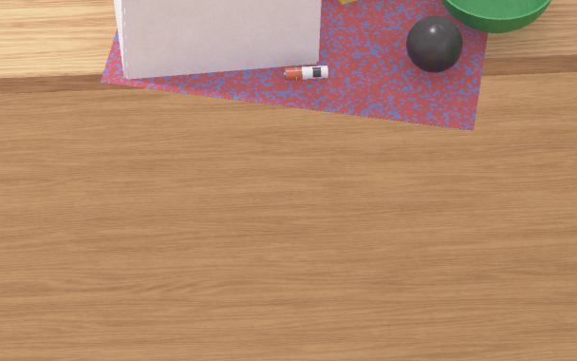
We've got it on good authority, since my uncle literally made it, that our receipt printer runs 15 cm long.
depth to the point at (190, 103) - 384 cm
